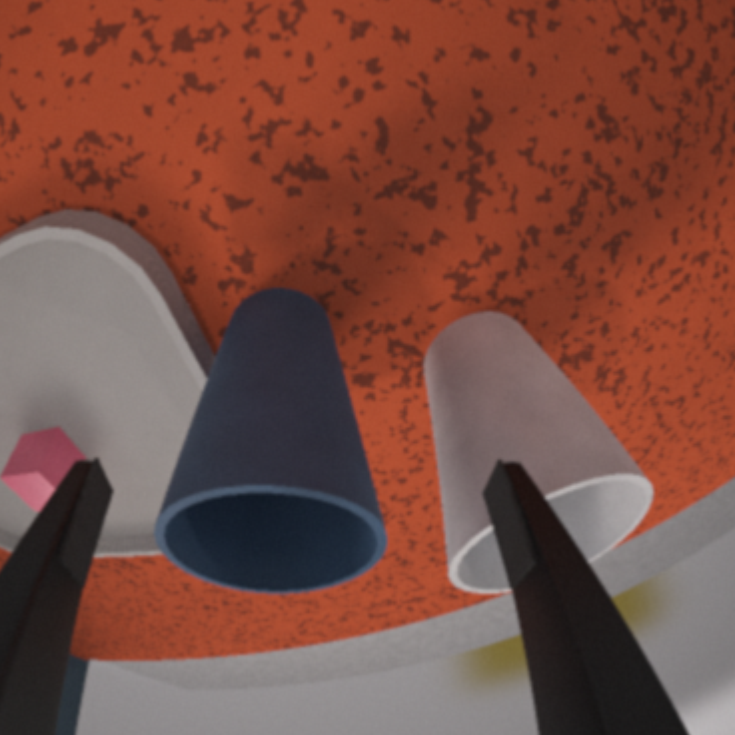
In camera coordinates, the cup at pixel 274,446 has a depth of 4.5 inches.
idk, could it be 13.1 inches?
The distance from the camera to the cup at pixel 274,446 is 4.5 inches.
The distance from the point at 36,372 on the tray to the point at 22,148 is 4.9 inches.
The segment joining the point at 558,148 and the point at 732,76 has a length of 4.8 inches.
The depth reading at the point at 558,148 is 6.7 inches.
